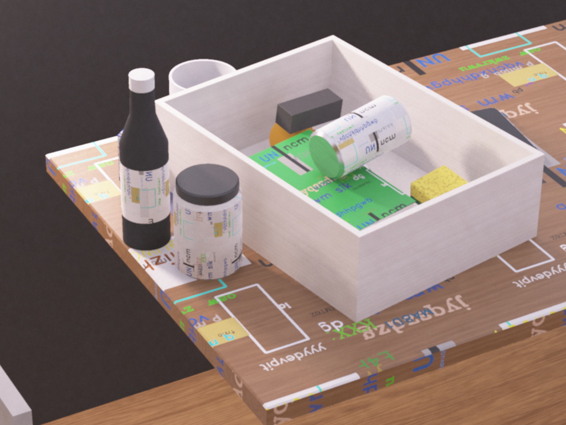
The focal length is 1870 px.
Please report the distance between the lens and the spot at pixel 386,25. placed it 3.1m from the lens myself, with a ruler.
3.1m
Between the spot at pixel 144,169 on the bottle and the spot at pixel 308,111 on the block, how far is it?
0.28m
